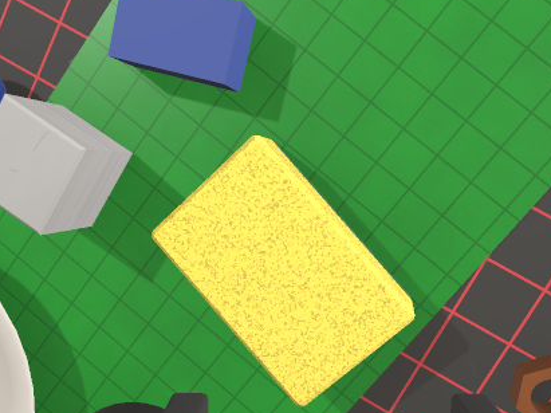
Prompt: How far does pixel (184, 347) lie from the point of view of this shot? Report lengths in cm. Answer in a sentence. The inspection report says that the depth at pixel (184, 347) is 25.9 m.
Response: It looks closer to 25.9 cm, so I'd double-check that 25.9 m.

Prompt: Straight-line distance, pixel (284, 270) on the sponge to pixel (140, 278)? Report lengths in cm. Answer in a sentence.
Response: My estimate is 8.5 cm.

